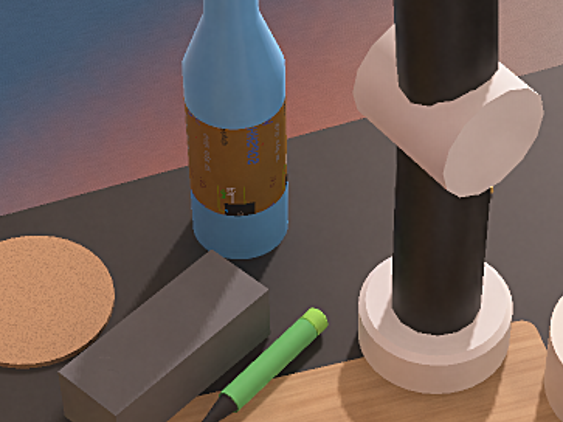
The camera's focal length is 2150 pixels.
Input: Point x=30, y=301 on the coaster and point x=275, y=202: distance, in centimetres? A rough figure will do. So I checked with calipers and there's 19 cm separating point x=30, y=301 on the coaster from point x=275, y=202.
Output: 19 cm
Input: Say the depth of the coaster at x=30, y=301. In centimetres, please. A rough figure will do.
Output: about 155 cm
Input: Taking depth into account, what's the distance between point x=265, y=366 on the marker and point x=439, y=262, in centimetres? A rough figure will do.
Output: about 15 cm
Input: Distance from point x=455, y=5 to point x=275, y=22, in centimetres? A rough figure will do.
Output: about 202 cm
